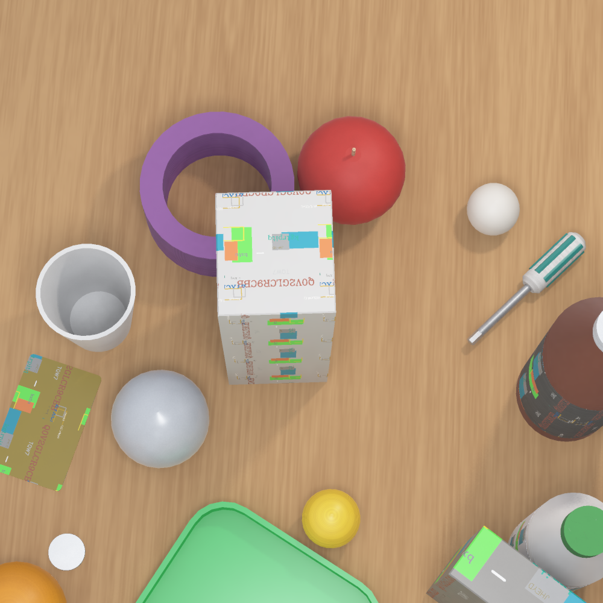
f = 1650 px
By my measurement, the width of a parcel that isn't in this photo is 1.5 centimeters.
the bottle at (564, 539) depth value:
98.7 centimeters
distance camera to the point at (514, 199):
116.4 centimeters
